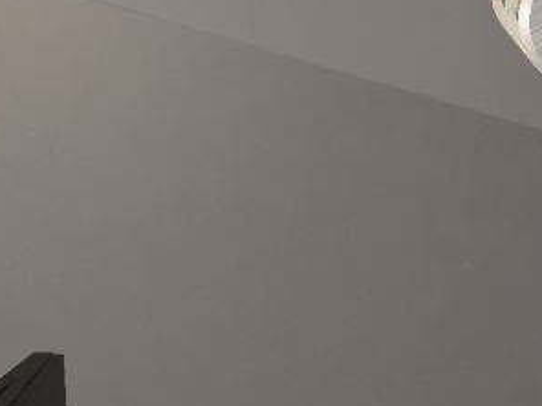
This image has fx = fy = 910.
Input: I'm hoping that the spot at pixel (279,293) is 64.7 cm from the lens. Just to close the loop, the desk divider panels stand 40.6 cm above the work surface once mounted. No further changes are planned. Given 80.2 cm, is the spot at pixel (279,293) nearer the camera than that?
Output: Nope.
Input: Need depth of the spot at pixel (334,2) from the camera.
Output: About 50.4 cm.
